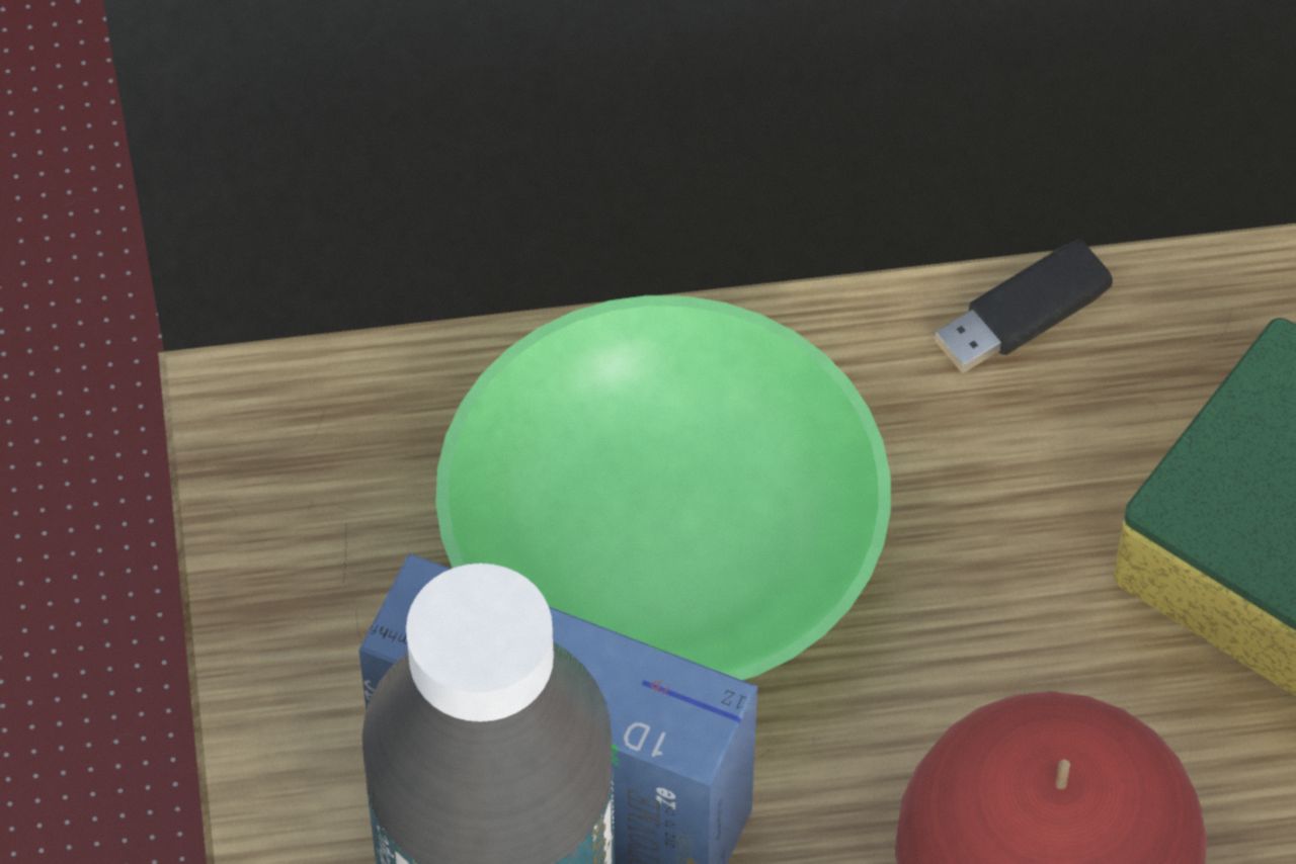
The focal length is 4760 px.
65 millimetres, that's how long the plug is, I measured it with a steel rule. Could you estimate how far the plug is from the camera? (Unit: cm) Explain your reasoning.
Physical span ~ 6.5 cm (given)
Endpoints: (946, 354), (1099, 260)
Span in pixels = sqrt((1099 - 946)**2 + (354 - 260)**2) = 180 px
Distance from the camera = focal length * physical span / span in pixels = 4760 * 6.5 / 180 = 171.9 cm
